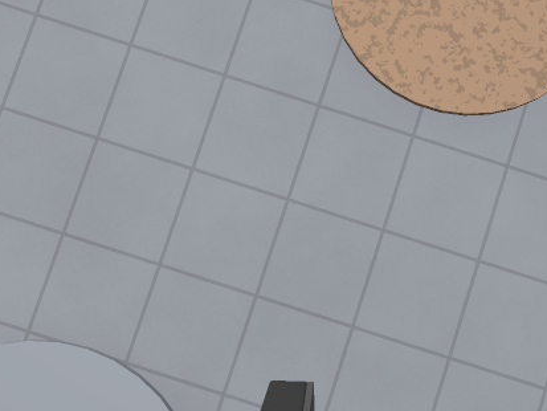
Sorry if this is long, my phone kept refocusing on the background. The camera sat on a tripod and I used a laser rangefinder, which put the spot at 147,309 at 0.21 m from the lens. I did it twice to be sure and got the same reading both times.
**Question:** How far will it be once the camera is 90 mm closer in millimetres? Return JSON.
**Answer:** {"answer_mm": 120}

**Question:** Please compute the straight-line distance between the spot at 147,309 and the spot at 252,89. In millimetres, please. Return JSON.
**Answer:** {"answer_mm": 61}

